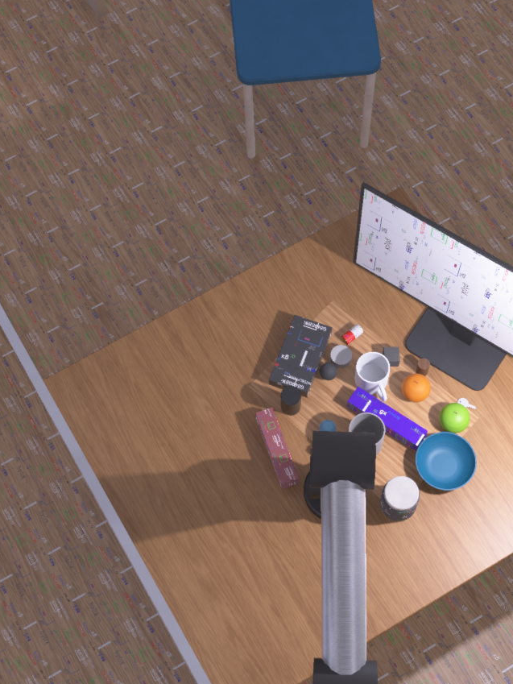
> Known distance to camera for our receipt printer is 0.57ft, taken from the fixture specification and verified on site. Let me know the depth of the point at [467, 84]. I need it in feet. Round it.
14
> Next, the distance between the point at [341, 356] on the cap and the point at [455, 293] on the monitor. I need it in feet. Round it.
1
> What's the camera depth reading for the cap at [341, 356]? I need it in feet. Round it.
10
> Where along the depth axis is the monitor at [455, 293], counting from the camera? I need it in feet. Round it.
9
